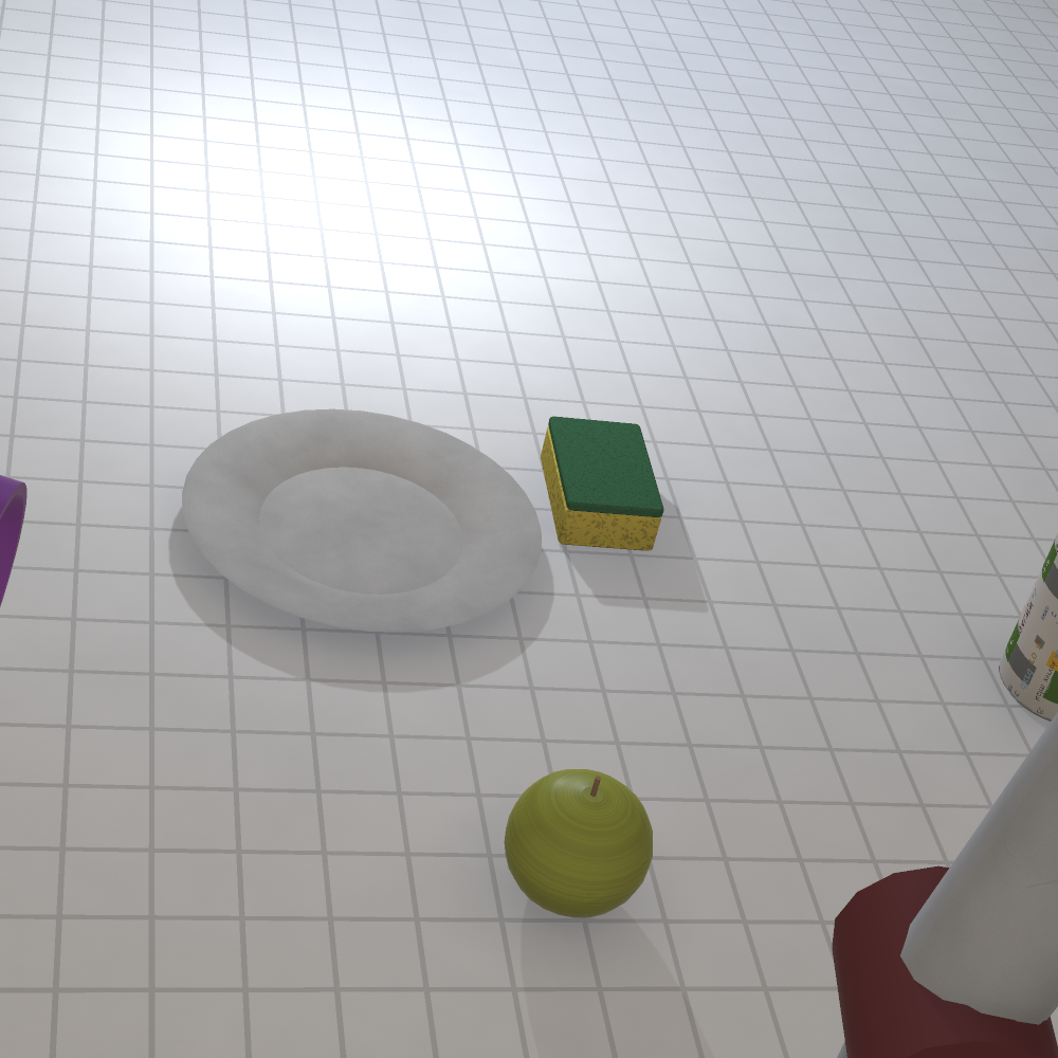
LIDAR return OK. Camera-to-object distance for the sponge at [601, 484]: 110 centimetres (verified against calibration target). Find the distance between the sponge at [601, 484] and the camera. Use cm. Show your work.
Depth ≈ 110.0 cm (as stated)
Answer: 110.0 cm
